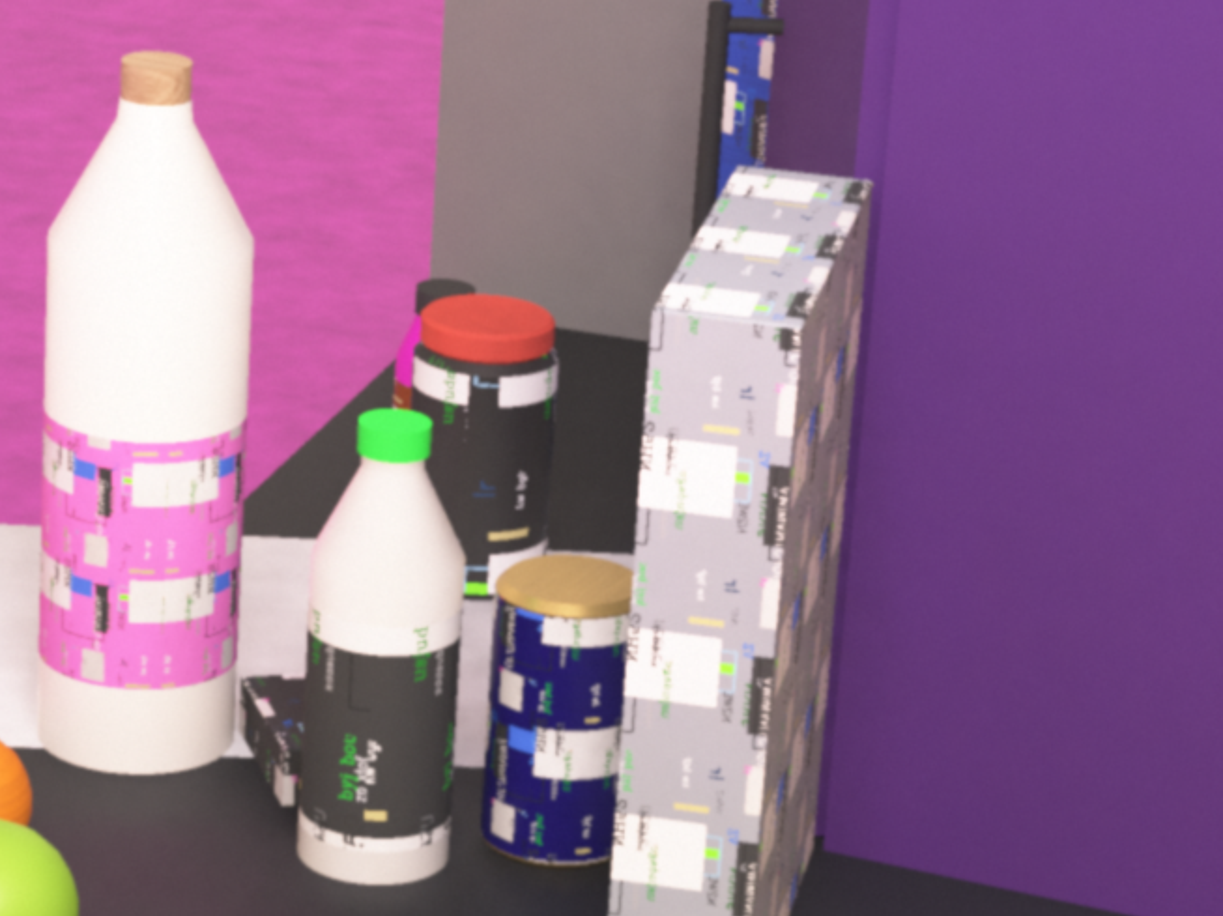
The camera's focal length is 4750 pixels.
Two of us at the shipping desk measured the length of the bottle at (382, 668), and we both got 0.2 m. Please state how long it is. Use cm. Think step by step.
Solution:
Real size: about 20.0 cm (as stated)
So the length is 20.0 cm.
